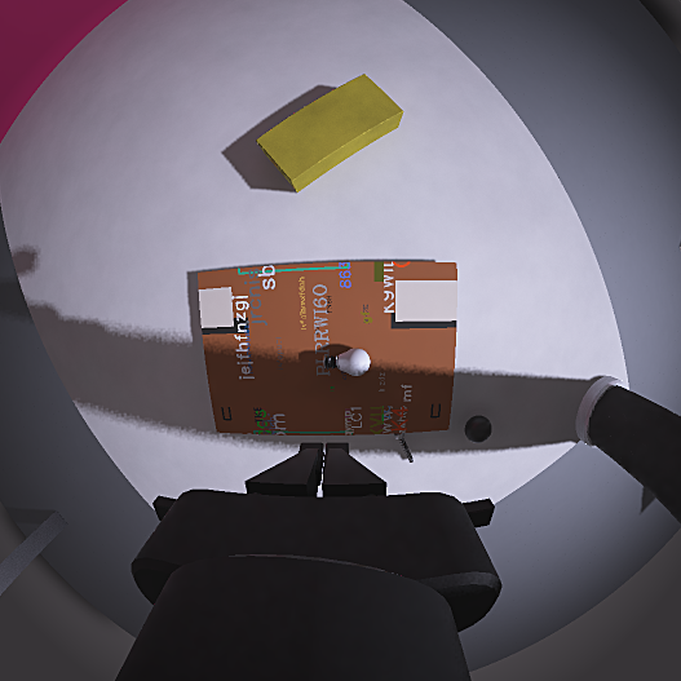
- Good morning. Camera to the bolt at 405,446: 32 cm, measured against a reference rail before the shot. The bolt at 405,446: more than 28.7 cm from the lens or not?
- Yes
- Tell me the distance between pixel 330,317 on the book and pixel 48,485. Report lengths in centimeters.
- 311 cm
